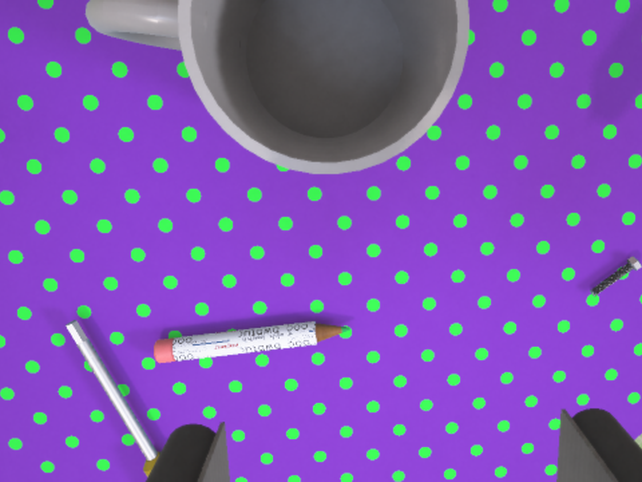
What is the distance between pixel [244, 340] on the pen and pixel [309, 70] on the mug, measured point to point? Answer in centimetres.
12.3cm
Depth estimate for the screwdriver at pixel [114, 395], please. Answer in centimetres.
26.9cm
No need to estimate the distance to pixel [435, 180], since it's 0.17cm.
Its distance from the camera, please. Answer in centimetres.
Roughly 25.4cm. The 0.17cm figure must have the wrong number or unit.
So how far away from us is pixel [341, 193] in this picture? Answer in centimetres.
25.6cm
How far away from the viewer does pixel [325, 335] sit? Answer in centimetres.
26.3cm
